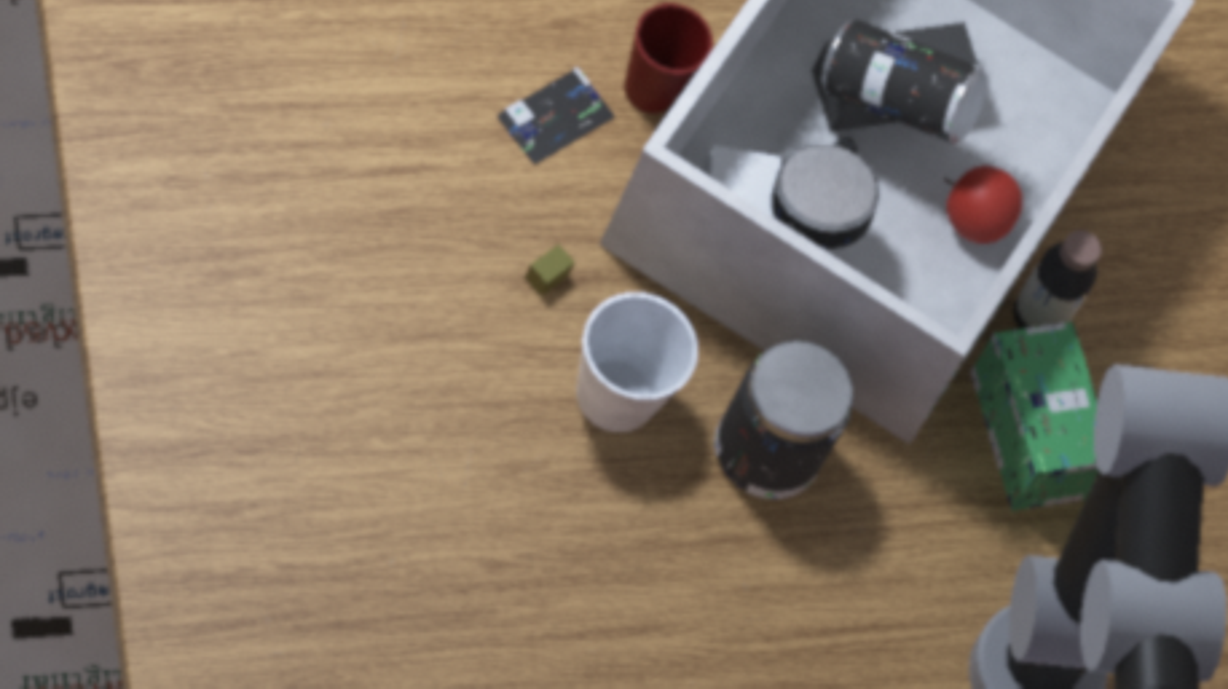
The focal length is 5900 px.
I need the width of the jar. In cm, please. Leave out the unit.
9

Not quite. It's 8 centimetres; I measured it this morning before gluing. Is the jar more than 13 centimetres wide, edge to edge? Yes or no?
no

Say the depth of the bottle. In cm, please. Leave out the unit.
442

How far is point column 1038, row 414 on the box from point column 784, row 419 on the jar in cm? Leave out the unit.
21

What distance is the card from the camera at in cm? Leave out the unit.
448

